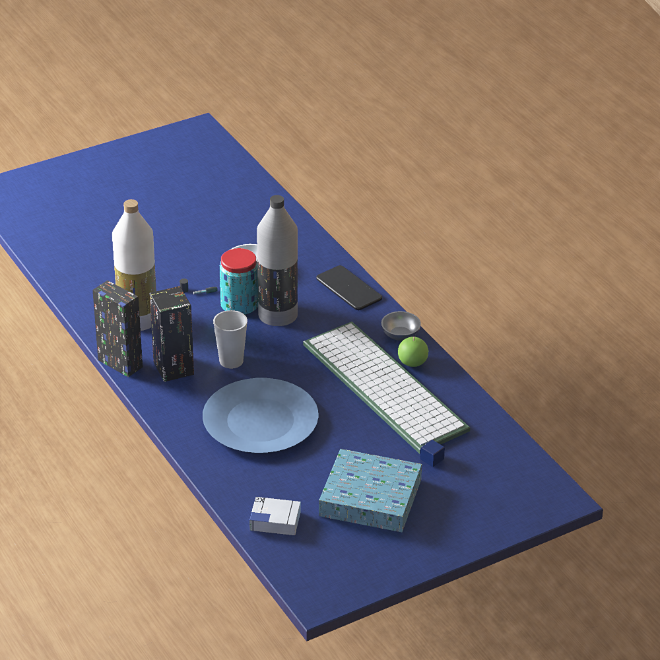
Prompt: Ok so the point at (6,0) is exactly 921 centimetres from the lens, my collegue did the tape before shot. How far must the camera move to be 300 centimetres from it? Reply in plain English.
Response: It works out to 621 centimetres.

